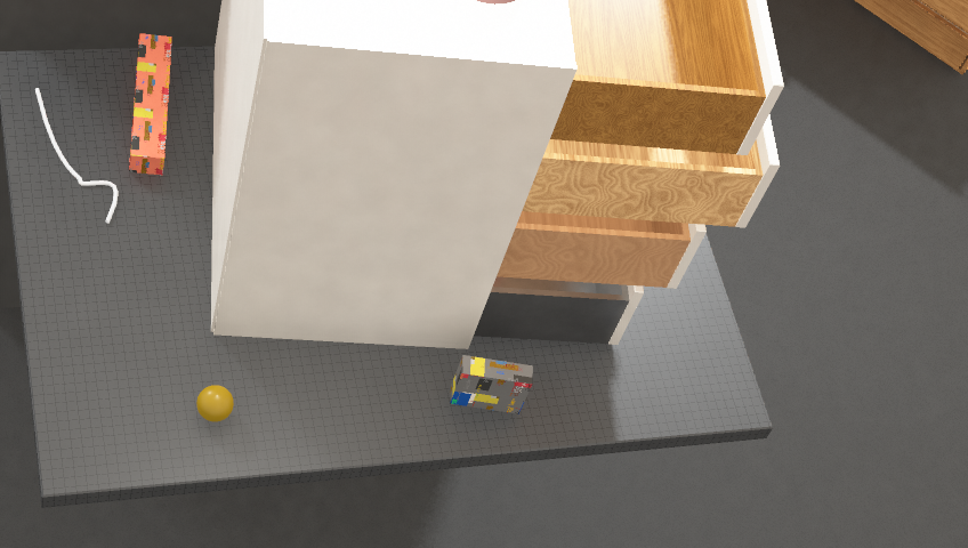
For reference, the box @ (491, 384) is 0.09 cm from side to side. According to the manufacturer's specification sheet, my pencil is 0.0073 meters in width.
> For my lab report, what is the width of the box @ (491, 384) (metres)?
About 0.09 meters, going by the photo. Is 0.09 cm a typo?
